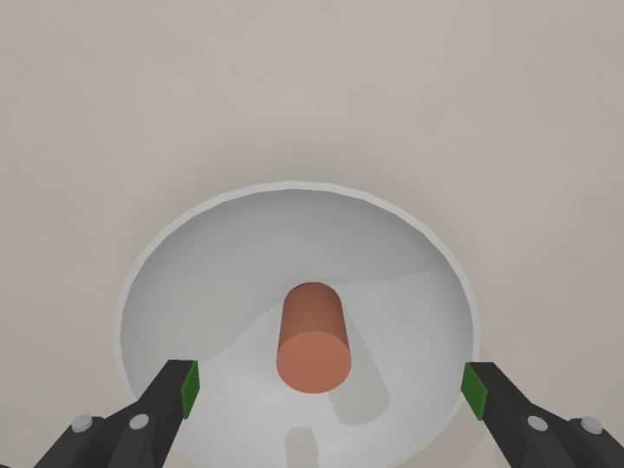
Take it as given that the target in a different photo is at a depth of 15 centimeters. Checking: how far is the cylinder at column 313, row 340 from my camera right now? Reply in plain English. In camera coordinates, the cylinder at column 313, row 340 has a depth of 14.1 centimeters.
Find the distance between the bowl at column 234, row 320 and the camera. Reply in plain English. The bowl at column 234, row 320 sits 18.7 centimeters from the camera.
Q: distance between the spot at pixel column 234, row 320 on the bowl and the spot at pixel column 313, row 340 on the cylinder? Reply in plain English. Measured in 3D, the distance from the spot at pixel column 234, row 320 on the bowl to the spot at pixel column 313, row 340 on the cylinder is 6.3 centimeters.
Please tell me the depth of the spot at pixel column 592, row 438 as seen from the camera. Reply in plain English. The spot at pixel column 592, row 438 has a depth from the camera of 9.1 centimeters.
